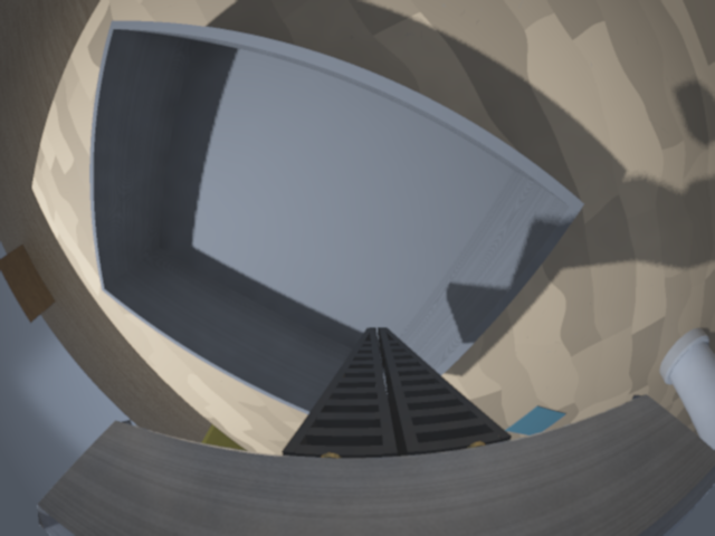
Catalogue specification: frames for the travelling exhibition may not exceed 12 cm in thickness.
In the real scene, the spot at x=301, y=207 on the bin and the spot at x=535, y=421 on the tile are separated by 38 cm, point to point.
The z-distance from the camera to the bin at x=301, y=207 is 21 cm.
